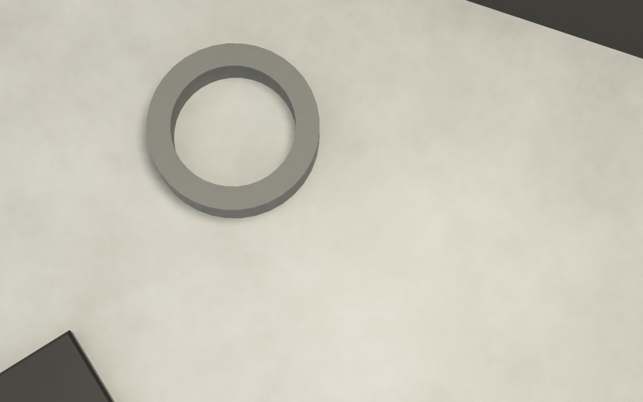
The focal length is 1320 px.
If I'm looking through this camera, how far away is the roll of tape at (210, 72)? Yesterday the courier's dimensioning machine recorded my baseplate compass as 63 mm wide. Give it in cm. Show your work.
True size ≈ 10.4 cm
Opposite edges: (146, 130), (319, 130)
Apparent size = 319 - 146 = 173 px
Depth = focal length · true size / apparent size = 1320 · 10.4 / 173 = 79.4 cm
